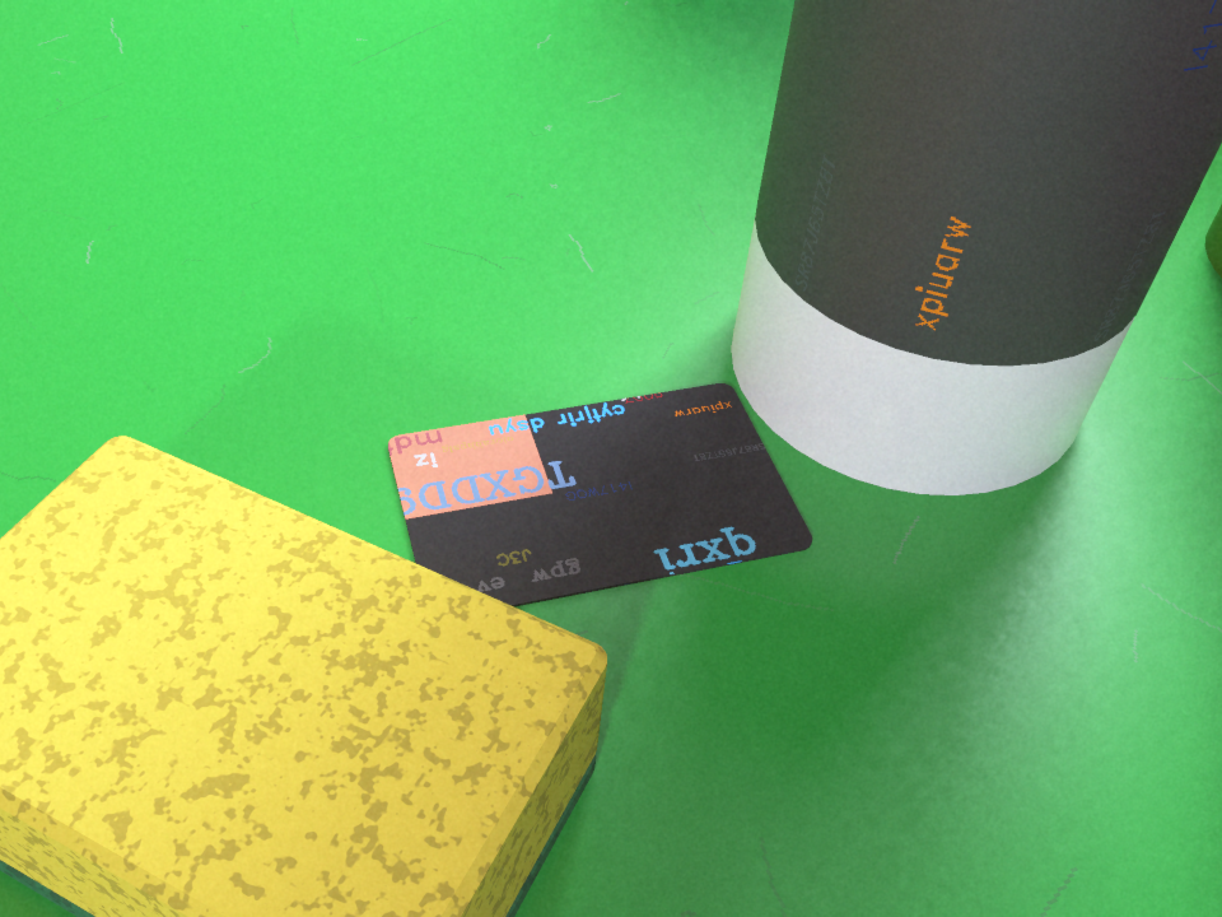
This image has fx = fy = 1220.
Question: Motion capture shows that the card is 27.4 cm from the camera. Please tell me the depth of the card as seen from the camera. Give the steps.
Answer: Distance = 27.4 cm (as stated)
So the depth is 27.4 cm.
